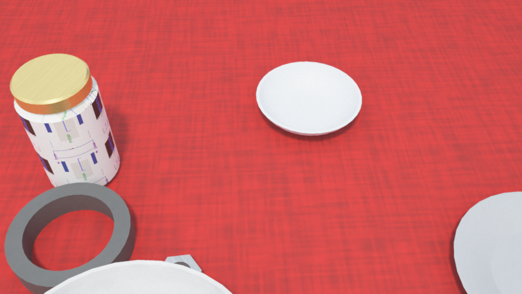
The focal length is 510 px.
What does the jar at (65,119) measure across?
6.6 cm

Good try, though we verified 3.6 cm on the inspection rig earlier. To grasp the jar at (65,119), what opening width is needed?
3.6 cm

